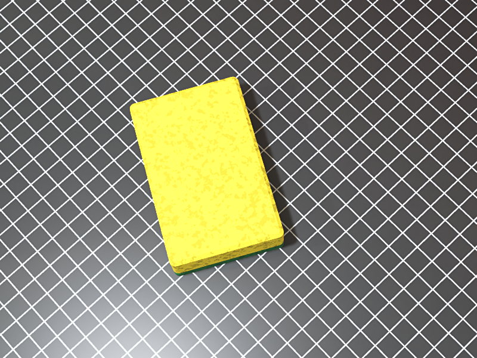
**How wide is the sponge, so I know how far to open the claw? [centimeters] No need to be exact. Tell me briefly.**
Probably around 6 centimeters.

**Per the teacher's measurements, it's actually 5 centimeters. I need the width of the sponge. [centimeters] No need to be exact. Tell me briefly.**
The answer is 5 centimeters.

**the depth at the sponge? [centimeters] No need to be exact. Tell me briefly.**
42 centimeters from the camera.

